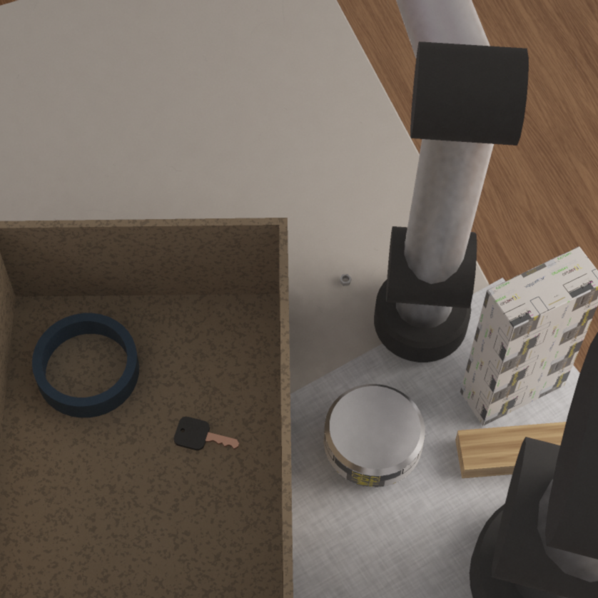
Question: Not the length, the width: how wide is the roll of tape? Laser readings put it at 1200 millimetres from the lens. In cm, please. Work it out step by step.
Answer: Distance ~ 120.0 cm (your figure)
Edge pixels: (36, 379), (136, 351)
Span in pixels = sqrt((136 - 36)**2 + (379 - 351)**2) = 104 px
Focal length ~ 1330 px
Physical span = distance * span in pixels / focal length = 120.0 * 104 / 1330 = 9.4 cm
